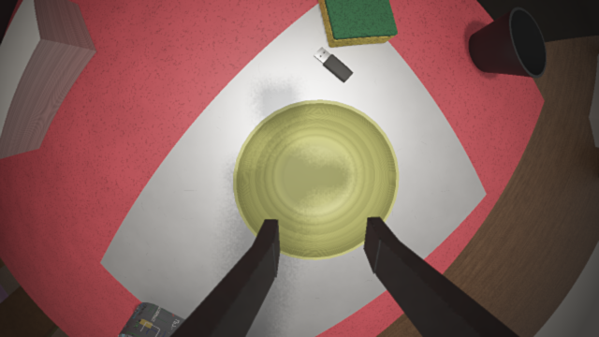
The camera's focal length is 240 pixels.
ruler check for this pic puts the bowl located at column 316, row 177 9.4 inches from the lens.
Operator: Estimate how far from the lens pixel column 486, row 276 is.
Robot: 42.8 inches from the camera.
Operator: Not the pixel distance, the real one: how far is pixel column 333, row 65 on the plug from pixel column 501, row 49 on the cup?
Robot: I get 7.2 inches.
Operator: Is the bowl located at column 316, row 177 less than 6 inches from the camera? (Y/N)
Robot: N
